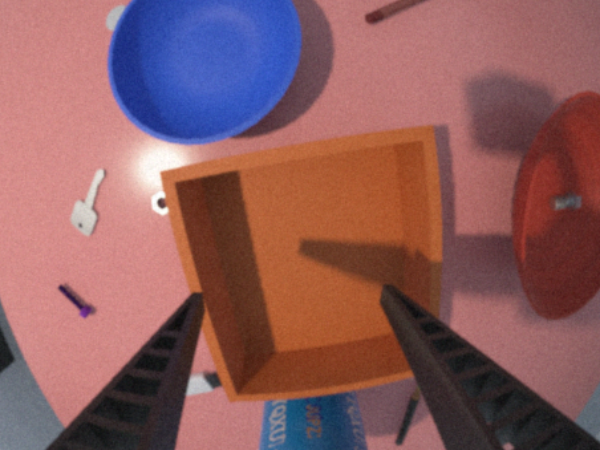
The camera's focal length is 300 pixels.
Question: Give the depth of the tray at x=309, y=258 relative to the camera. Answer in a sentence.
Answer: The distance from the camera to the tray at x=309, y=258 is 18.4 centimeters.

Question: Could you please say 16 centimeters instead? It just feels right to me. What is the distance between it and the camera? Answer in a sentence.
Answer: The camera sees the tray at x=309, y=258 at a depth of 18.4 centimeters.

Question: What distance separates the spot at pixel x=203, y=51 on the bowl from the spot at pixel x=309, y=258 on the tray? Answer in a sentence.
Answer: A string stretched from the spot at pixel x=203, y=51 on the bowl to the spot at pixel x=309, y=258 on the tray would measure 14.2 centimeters.

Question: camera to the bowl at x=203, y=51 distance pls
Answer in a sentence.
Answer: The z-distance from the camera to the bowl at x=203, y=51 is 14.7 centimeters.

